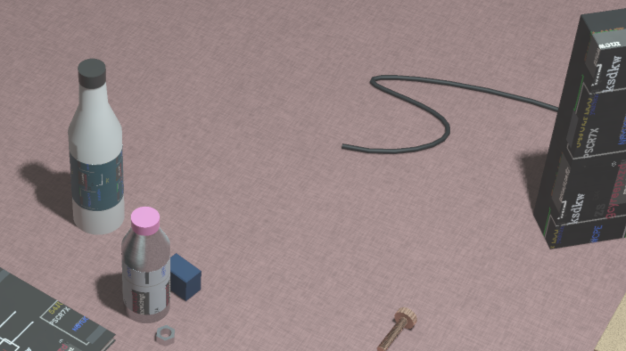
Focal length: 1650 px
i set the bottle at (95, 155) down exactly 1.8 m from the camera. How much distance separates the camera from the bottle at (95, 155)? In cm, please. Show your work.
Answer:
Depth = 180.0 cm (given)
There's nothing to calculate: the depth is 180.0 cm.
